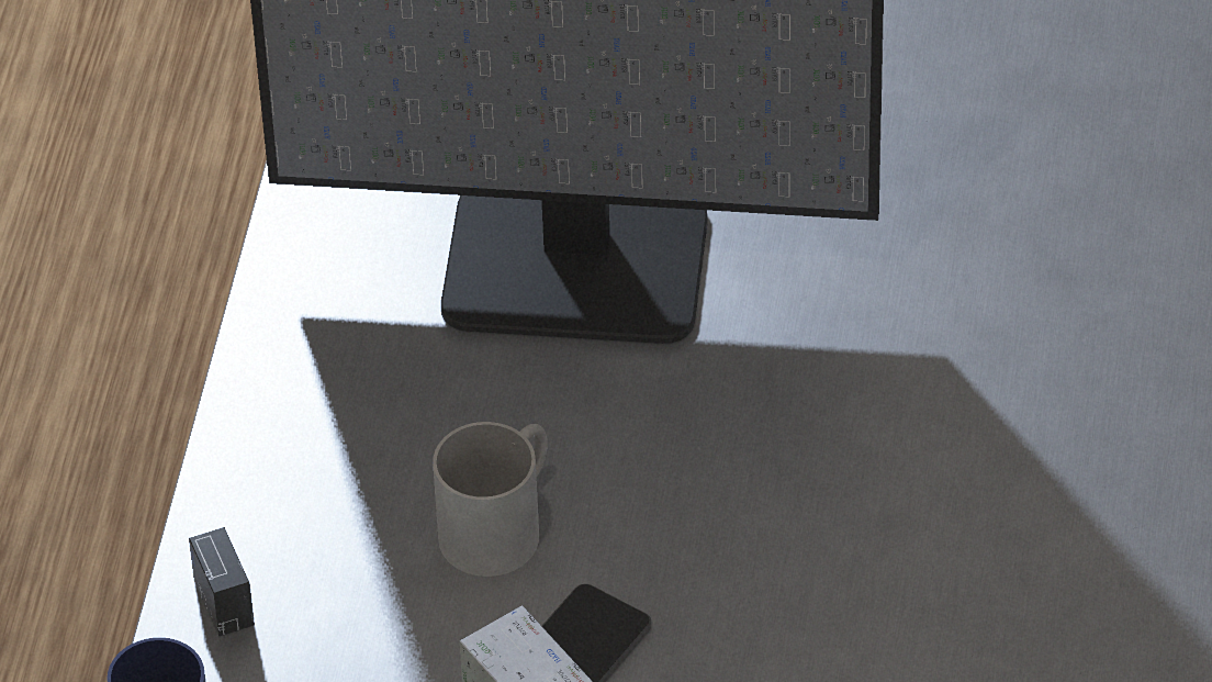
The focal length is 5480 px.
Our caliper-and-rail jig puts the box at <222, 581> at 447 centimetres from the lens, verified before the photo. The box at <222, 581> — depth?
447 centimetres
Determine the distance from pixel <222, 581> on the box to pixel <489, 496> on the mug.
Approximately 23 centimetres
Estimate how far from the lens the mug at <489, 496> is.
Approximately 446 centimetres
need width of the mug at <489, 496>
Approximately 8 centimetres
